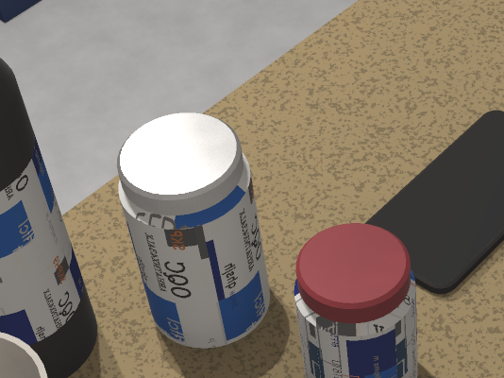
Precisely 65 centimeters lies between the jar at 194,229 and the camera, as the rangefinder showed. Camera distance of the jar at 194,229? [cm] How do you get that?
Depth = 65.0 cm (from the question)
So the depth is 65.0 cm.
